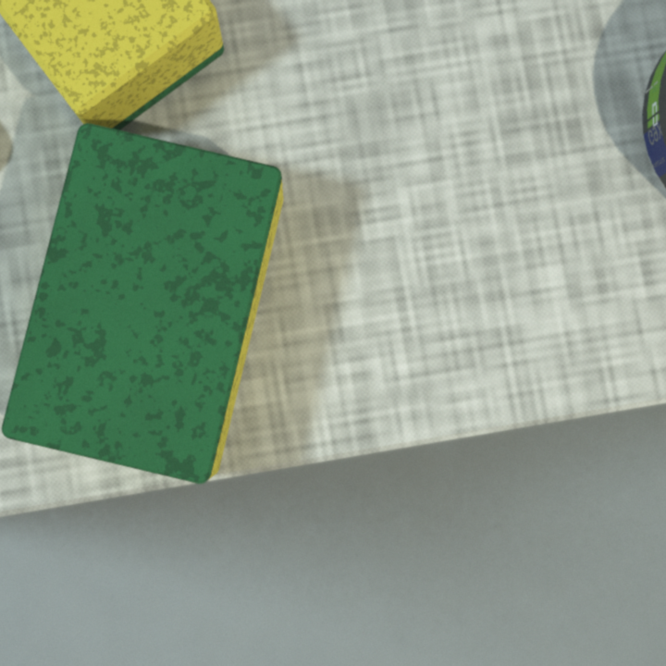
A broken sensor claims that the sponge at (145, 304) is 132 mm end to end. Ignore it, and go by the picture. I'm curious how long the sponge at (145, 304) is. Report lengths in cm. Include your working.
Distance ≈ 32.4 cm
Endpoints: (107, 462), (182, 145)
Span in the image = sqrt((182 - 107)^2 + (462 - 145)^2) = 326 px
Focal length ≈ 1000 px
Actual span = distance * span in the image / focal length = 32.4 * 326 / 1000 = 10.6 cm
